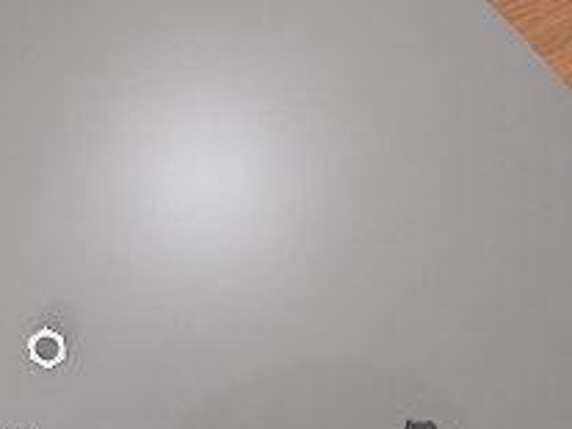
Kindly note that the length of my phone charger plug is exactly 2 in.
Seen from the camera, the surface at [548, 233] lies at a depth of 10.6 in.
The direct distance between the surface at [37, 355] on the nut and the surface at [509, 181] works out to 8.2 in.
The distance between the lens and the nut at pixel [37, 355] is 8.2 in.
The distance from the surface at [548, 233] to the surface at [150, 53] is 7.4 in.
